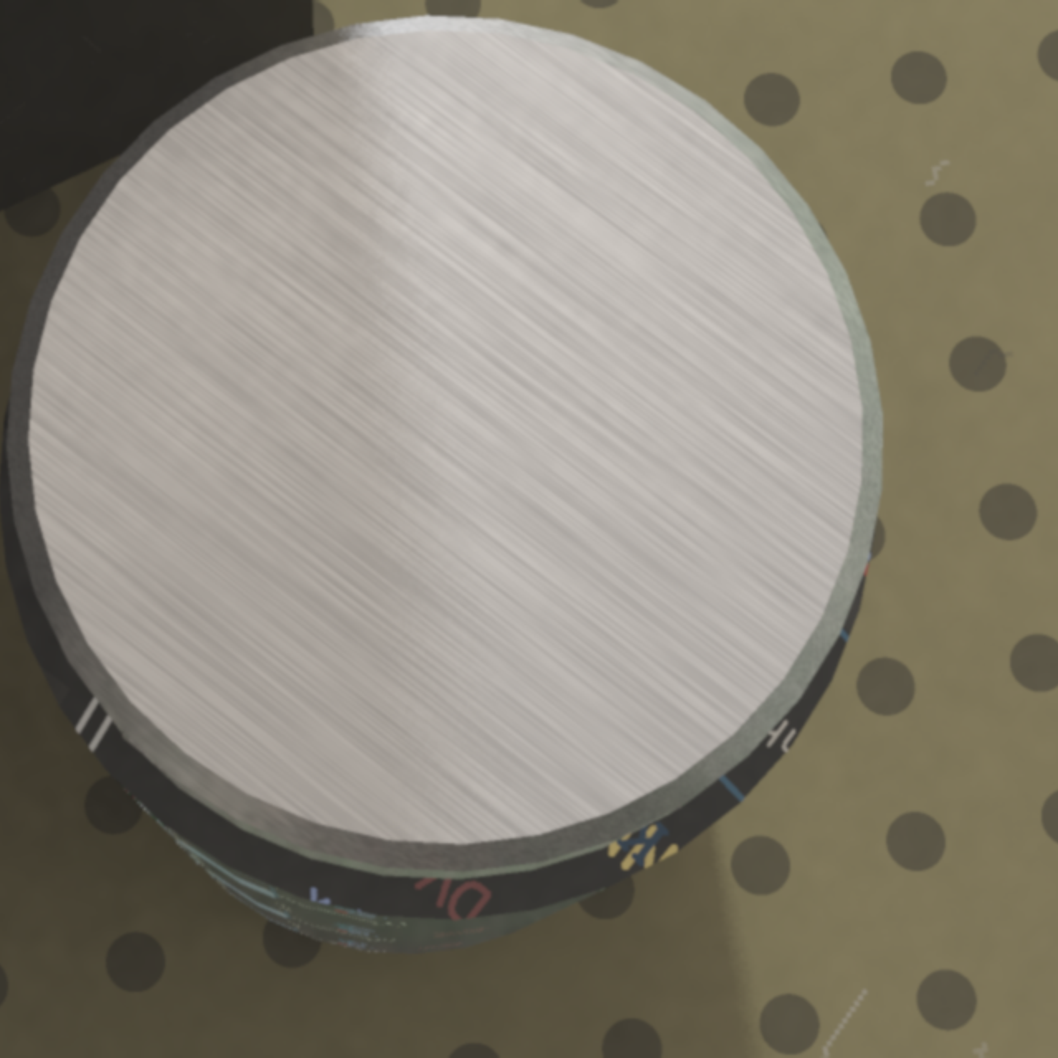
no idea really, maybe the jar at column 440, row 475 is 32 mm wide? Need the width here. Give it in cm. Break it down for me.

Depth ≈ 21.3 cm
Edges: (42, 667), (842, 267)
Span in pixels = √((842 - 42)² + (667 - 267)²) = 894 px
Focal length ≈ 2580 px
Real span = depth · span in pixels / focal length = 21.3 · 894 / 2580 = 7.4 cm
